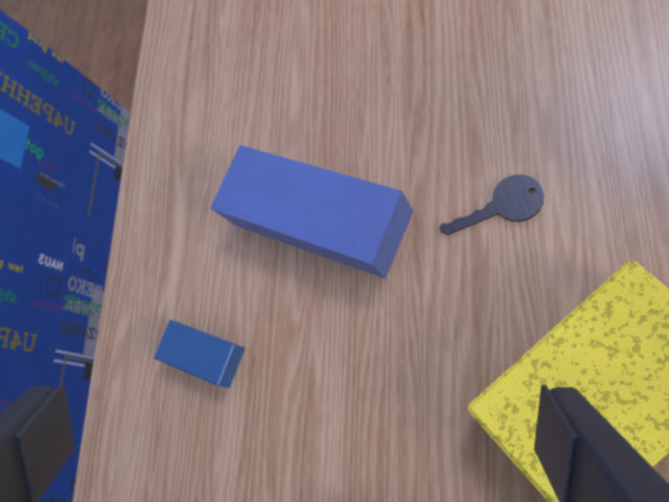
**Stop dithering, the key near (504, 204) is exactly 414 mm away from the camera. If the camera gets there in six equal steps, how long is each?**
69 mm

